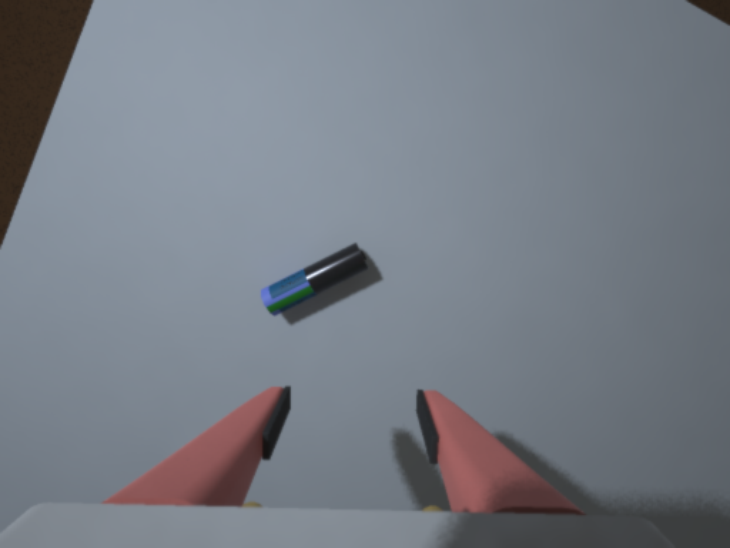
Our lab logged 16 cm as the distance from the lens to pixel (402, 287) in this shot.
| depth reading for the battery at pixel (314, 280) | 15 cm |
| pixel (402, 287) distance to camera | 16 cm |
